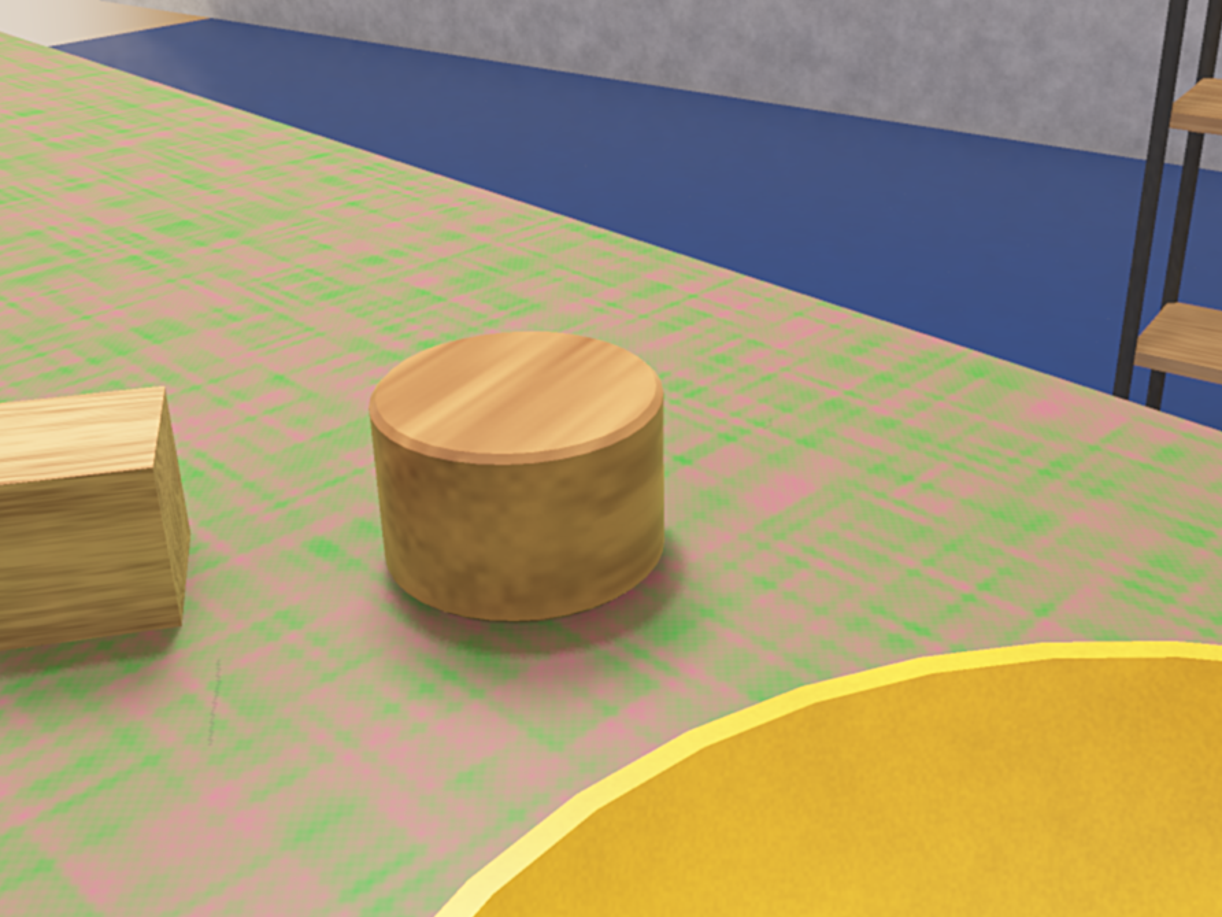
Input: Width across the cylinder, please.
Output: 0.049 meters.
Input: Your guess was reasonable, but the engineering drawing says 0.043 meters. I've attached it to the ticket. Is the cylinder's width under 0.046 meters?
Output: Yes.
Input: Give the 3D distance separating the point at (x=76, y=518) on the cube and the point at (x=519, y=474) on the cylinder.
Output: 0.063 meters.
